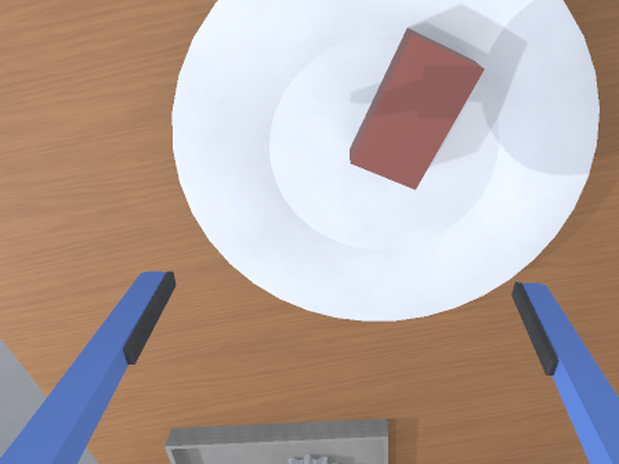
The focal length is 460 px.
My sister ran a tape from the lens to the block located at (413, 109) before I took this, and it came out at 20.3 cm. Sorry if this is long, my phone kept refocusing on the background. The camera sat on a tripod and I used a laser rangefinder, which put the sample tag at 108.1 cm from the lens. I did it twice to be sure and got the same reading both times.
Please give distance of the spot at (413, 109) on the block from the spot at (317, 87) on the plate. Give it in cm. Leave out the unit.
4.9
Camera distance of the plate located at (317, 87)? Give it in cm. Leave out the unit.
22.1
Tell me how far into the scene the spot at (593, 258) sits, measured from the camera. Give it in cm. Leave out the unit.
26.7
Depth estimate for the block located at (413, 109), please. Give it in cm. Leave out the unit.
20.3
